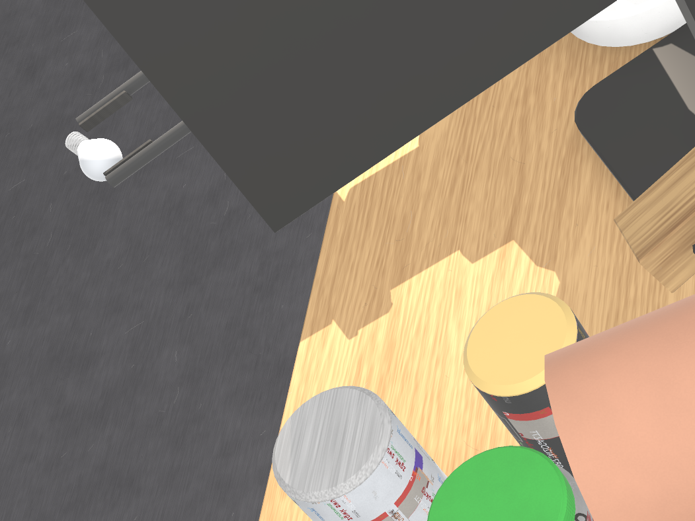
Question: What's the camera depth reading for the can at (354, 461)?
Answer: Roughly 1026 mm.

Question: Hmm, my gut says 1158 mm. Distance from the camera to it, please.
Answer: Roughly 1026 mm.

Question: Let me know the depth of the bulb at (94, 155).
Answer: Roughly 1276 mm.

